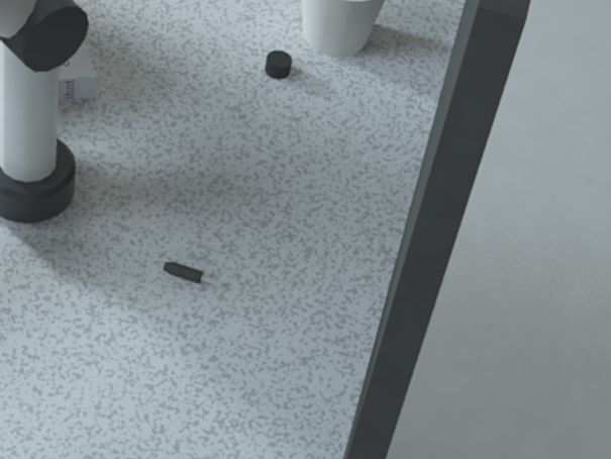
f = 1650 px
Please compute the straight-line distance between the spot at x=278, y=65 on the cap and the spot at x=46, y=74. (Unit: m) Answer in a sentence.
Measured in 3D, the distance from the spot at x=278, y=65 on the cap to the spot at x=46, y=74 is 0.285 metres.
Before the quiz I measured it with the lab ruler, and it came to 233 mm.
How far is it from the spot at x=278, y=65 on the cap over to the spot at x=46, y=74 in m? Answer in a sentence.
Between the spot at x=278, y=65 on the cap and the spot at x=46, y=74, the distance is 0.233 metres.
